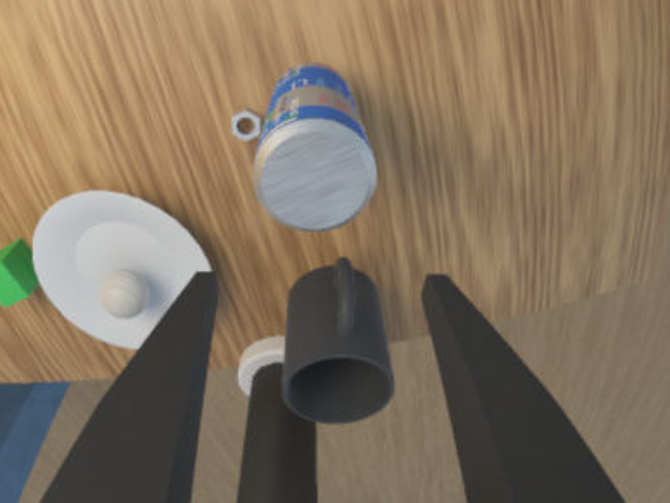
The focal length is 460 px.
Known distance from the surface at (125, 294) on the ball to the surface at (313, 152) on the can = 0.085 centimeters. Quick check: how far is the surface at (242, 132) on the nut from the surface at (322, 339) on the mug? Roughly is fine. Around 15 centimeters.
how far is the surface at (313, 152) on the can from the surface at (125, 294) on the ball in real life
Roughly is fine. I think there's been a mix-up: it looks like 23 centimeters, not 0.085 centimeters.
